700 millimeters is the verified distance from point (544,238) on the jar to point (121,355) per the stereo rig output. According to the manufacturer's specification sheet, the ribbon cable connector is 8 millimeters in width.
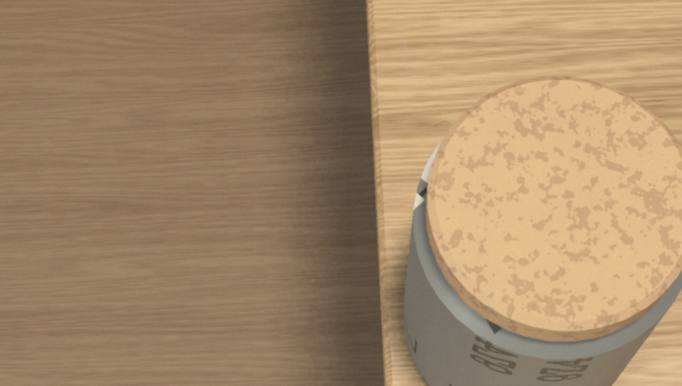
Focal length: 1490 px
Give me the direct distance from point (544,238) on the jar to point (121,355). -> 700 millimeters
